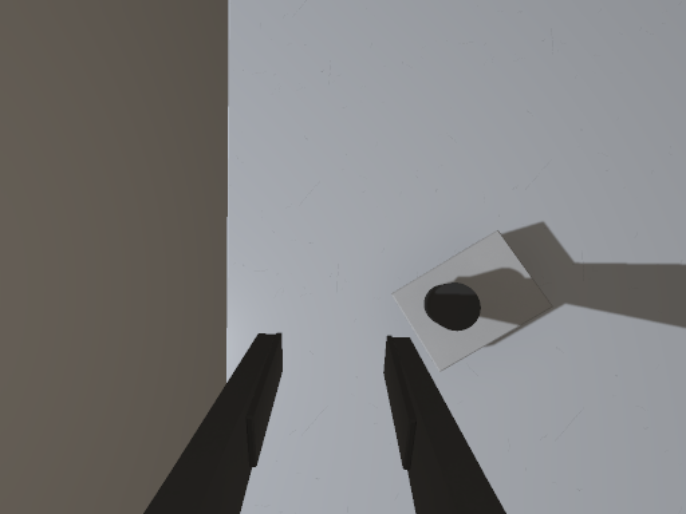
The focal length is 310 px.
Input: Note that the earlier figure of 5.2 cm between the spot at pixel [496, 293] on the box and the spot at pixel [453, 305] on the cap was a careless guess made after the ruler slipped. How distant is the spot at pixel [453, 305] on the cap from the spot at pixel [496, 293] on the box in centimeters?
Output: 4.5 cm
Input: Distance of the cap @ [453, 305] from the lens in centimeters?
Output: 15.7 cm
